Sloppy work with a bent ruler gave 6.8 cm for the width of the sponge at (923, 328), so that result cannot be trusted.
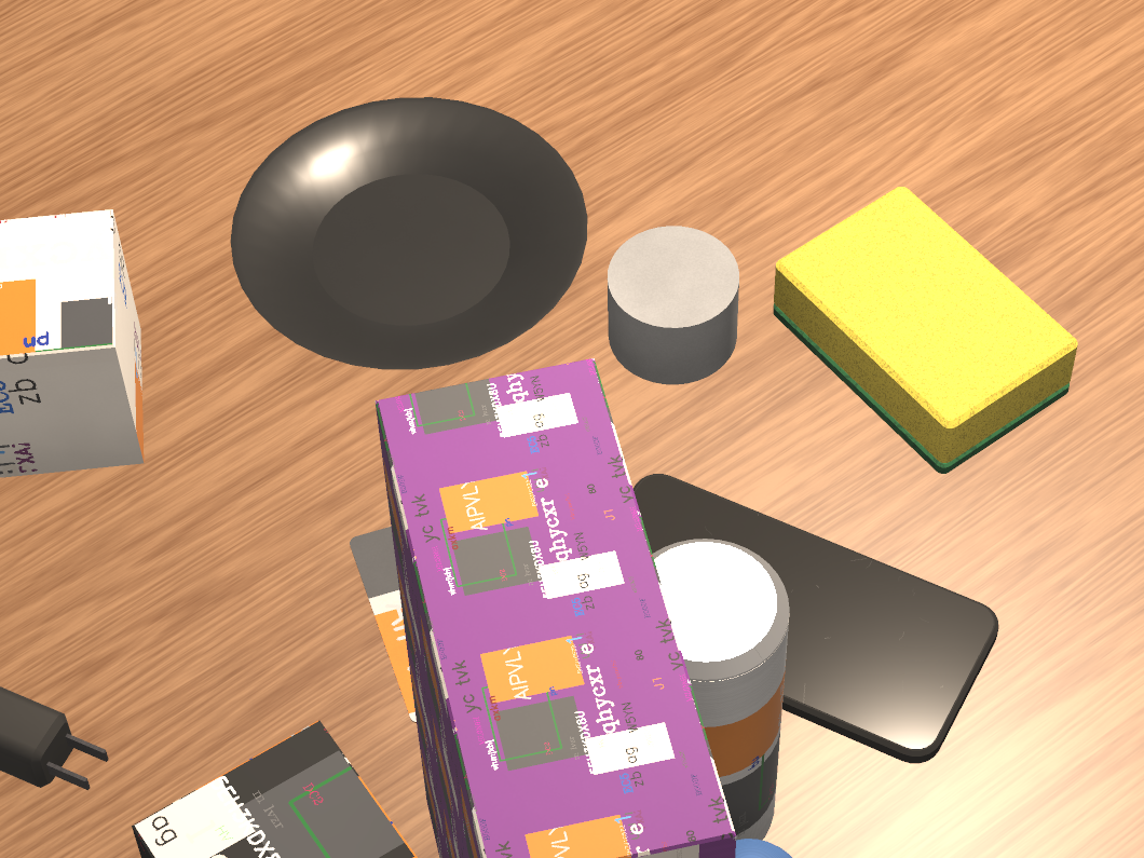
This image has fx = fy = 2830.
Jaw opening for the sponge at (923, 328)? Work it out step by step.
Depth ≈ 109.4 cm
Endpoints: (857, 394), (987, 259)
Size in pixels = √((987 - 857)² + (394 - 259)²) = 187 px
Real size = depth × size in pixels / focal length = 109.4 × 187 / 2830 = 7.2 cm
